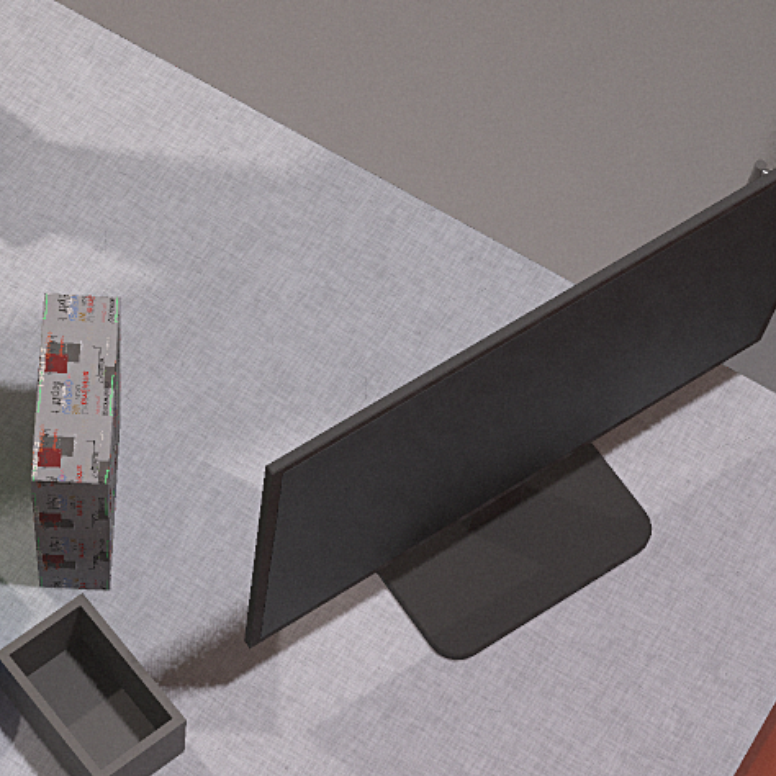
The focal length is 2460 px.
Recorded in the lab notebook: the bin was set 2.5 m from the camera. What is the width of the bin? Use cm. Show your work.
Depth: about 250.0 cm (your figure)
Opposite edges: (43, 739), (138, 663)
Apparent span = sqrt((138 - 43)^2 + (739 - 663)^2) = 122 px
Actual span = depth * apparent span / focal length = 250.0 * 122 / 2460 = 12.4 cm
